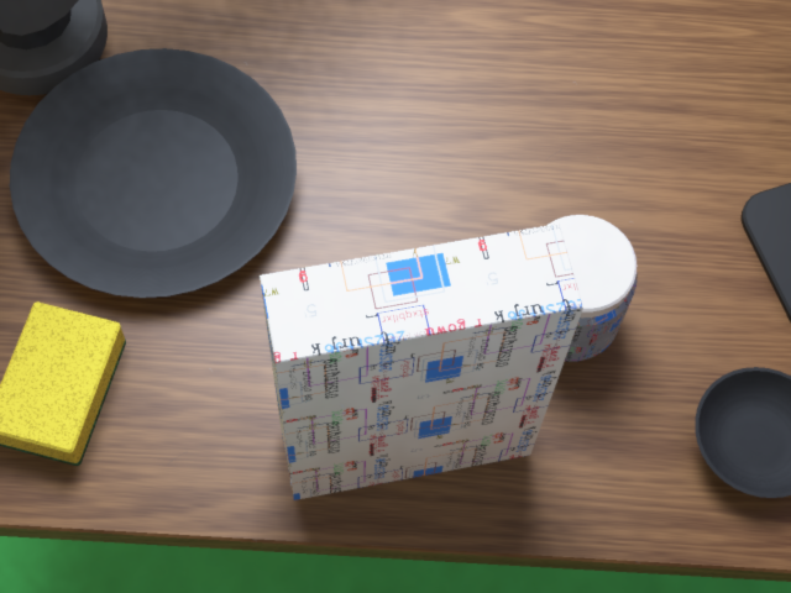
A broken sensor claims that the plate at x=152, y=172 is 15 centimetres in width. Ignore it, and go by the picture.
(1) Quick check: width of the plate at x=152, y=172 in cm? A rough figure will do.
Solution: About 24 centimetres.
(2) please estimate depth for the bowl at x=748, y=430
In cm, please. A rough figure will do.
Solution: About 112 centimetres.
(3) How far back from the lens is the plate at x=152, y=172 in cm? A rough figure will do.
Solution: About 121 centimetres.
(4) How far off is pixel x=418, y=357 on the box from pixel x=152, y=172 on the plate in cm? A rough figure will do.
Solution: About 42 centimetres.
